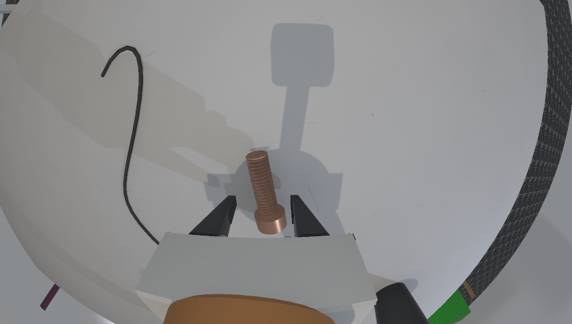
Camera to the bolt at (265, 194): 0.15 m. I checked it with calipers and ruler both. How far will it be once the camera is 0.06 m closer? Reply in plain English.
That would be 0.09 m.

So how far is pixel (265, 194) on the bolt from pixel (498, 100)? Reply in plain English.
Straight line: 0.266 m.

